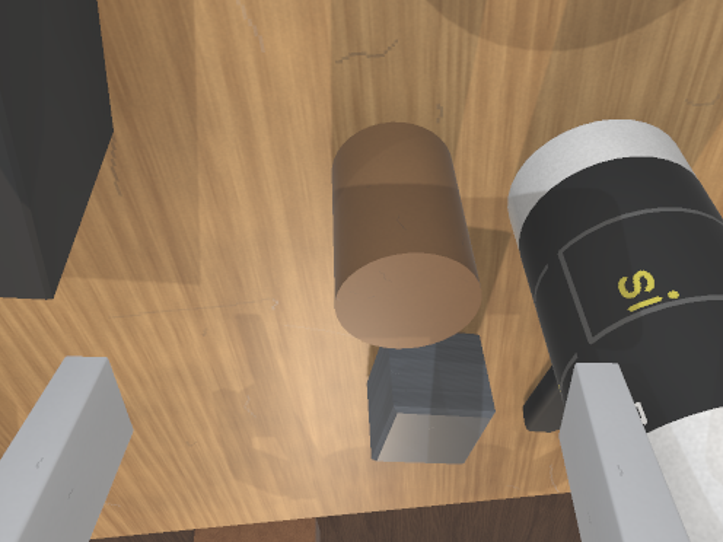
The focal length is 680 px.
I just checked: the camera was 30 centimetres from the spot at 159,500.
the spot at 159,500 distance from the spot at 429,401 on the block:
15.6 centimetres
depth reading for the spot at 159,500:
30 centimetres
